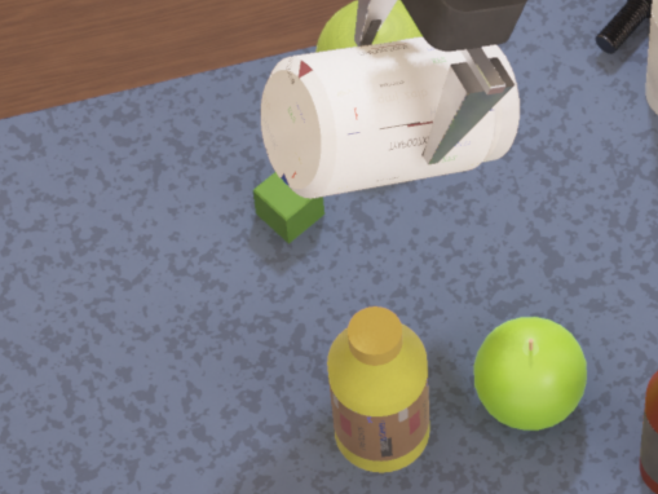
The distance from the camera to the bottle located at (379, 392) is 5.3 ft.
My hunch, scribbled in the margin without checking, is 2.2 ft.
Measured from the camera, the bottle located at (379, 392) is 5.3 ft away.
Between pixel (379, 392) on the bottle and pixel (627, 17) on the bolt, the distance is 1.1 ft.
